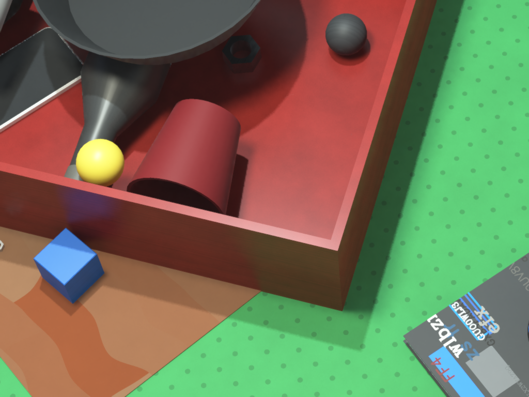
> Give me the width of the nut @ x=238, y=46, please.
0.04 meters
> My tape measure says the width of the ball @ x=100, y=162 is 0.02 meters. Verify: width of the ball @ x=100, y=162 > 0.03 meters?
no
